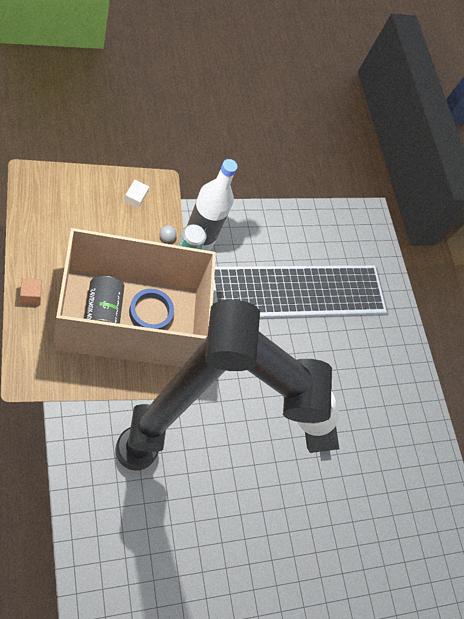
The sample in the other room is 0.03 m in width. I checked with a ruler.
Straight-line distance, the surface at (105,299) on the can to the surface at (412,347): 0.75 m.
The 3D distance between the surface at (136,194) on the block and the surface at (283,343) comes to 0.49 m.
